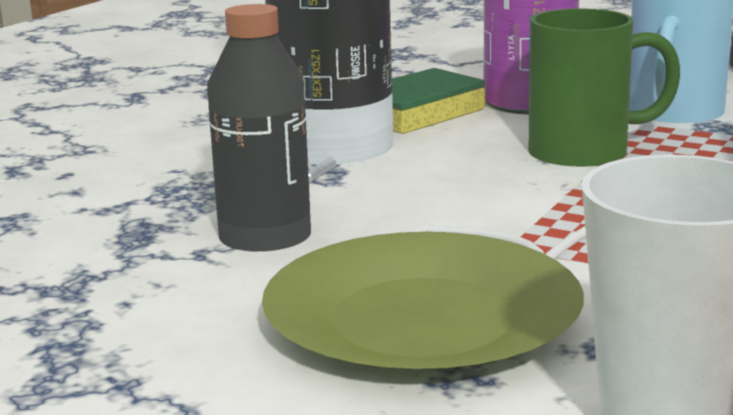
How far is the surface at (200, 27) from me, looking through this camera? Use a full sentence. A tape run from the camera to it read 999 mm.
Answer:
Along the camera's viewing axis, the surface at (200, 27) is 999 mm out.
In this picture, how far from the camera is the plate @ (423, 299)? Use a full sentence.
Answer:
The camera is separated from the plate @ (423, 299) by 510 mm.
